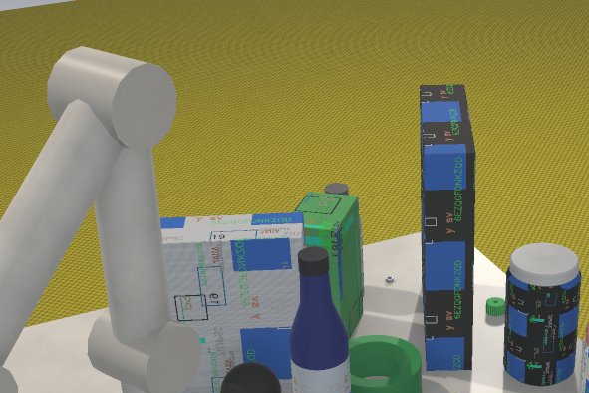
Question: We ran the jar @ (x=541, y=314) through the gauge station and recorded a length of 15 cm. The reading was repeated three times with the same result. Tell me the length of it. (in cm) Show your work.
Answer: True size = 15.0 cm, as given
No estimate is needed, so the answer is 15.0 cm.
